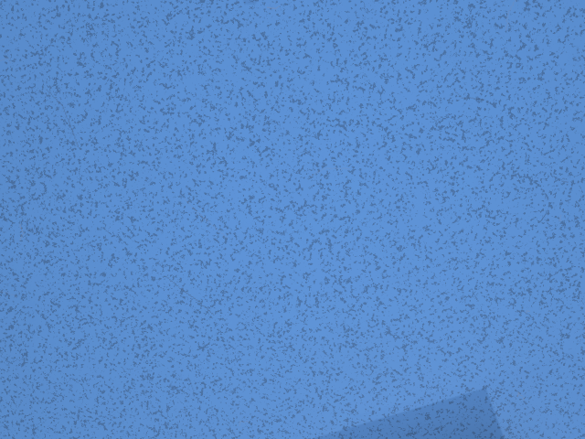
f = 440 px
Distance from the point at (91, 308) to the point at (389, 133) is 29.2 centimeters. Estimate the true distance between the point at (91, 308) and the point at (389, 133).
The answer is 29.2 centimeters.

